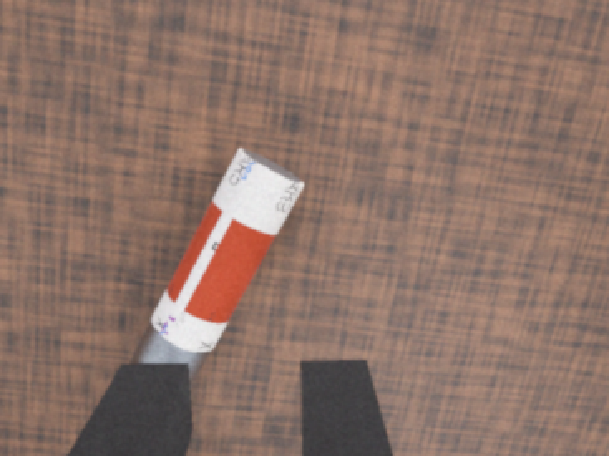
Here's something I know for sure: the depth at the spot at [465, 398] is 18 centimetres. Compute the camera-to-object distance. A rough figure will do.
18 centimetres
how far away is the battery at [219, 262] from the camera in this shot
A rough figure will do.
14 centimetres
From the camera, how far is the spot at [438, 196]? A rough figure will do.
16 centimetres
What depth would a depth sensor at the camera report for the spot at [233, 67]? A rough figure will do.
15 centimetres
